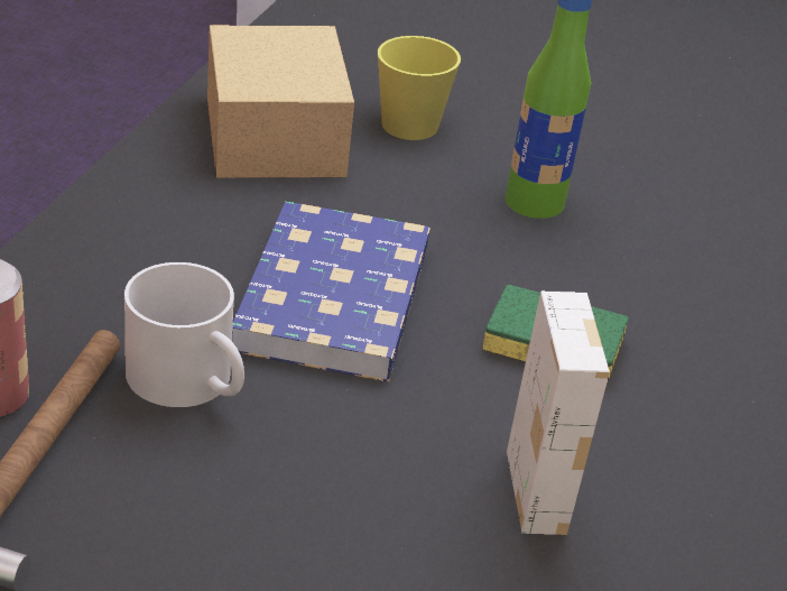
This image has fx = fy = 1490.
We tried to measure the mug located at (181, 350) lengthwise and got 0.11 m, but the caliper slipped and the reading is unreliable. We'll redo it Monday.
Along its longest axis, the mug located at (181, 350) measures 0.12 m.
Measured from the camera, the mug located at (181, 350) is 1.21 m away.
